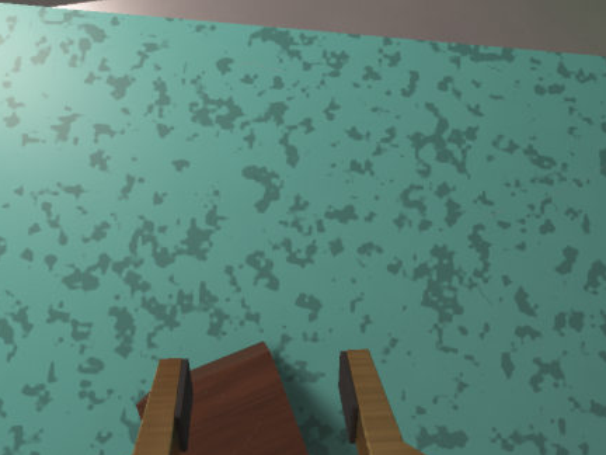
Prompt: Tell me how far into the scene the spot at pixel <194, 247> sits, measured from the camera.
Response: 26.4 cm

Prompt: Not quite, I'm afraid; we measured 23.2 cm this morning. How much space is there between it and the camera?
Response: 23.2 cm

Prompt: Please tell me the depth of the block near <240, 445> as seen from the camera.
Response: 17.7 cm

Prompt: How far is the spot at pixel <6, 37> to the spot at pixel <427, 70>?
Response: 20.5 cm

